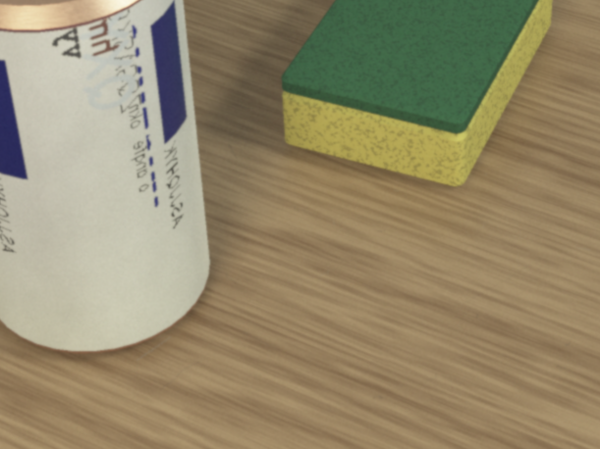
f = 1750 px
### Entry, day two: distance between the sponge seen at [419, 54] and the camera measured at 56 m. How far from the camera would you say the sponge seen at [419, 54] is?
That 56 m doesn't fit this picture. I'd estimate 55.6 centimetres.

